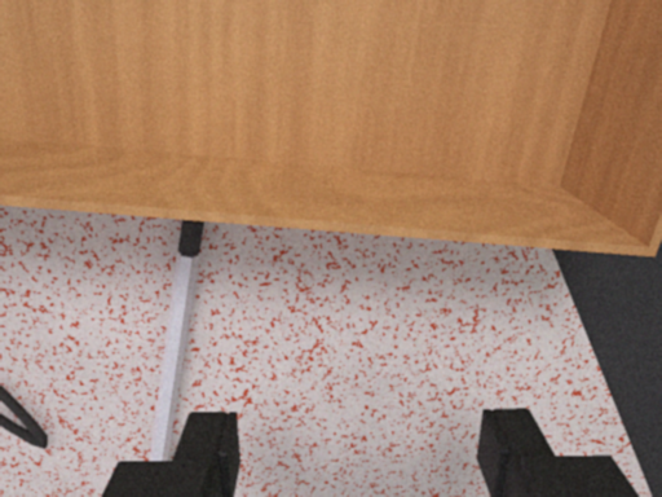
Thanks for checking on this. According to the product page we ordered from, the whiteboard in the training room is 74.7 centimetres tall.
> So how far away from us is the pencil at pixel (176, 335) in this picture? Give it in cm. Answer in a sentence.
The pencil at pixel (176, 335) sits about 20.1 centimetres away.
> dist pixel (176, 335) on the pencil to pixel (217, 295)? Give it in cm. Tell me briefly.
About 2.2 centimetres apart.
